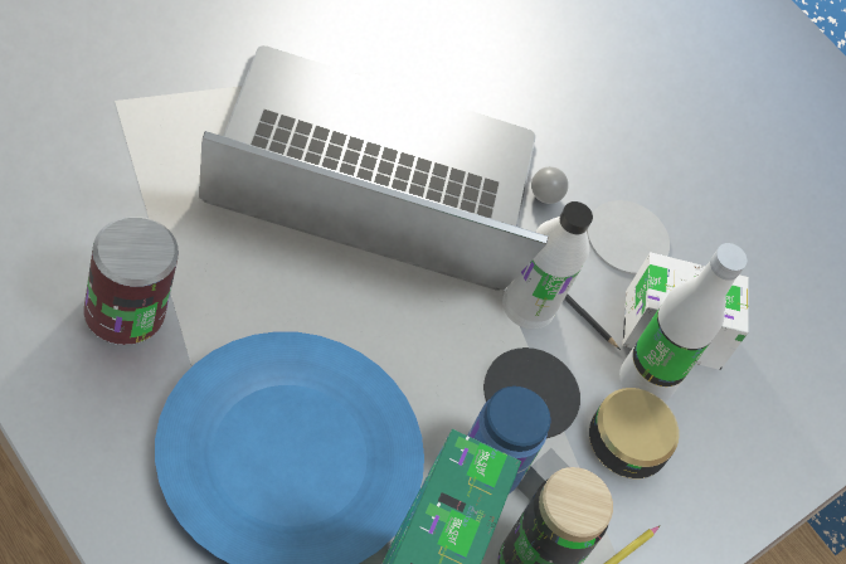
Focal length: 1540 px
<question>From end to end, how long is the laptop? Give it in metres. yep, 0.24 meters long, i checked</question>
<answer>0.24 meters</answer>
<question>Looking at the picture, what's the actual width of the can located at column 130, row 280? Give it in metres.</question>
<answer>approximately 0.05 meters</answer>
